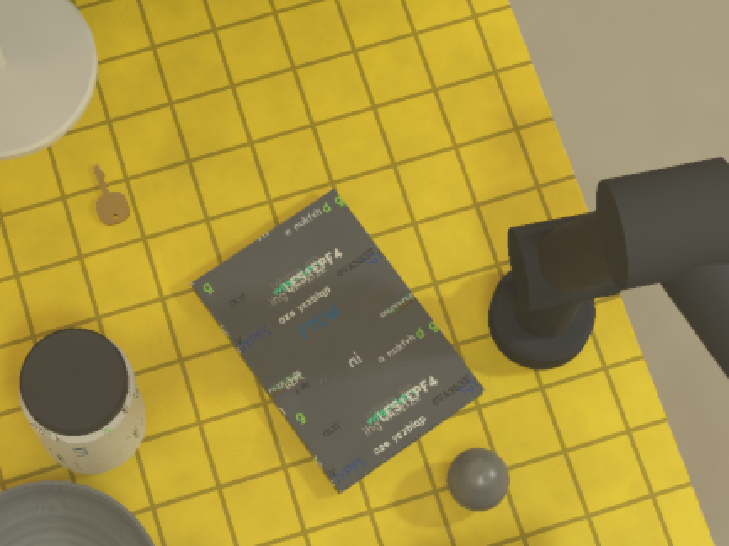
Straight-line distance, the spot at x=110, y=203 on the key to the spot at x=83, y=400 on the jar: 22.8 cm.
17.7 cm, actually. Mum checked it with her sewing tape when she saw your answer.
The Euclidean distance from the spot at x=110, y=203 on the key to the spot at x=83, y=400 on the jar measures 17.7 cm.
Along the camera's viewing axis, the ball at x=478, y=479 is 109 cm out.
